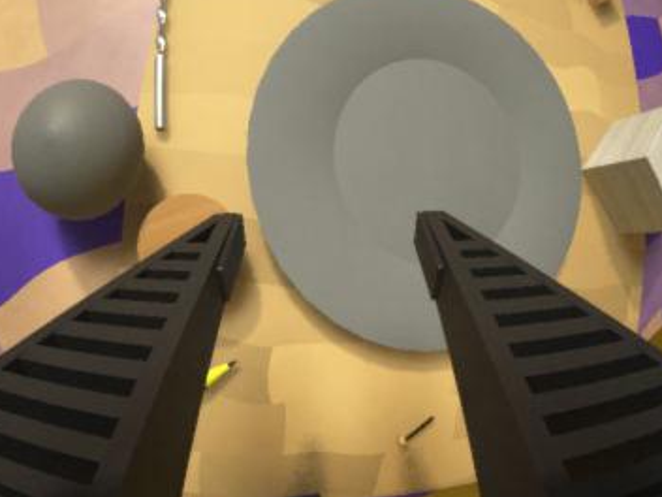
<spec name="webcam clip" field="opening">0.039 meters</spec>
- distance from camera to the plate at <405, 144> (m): 0.198
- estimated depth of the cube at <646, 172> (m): 0.185
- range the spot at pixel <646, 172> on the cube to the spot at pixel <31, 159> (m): 0.287
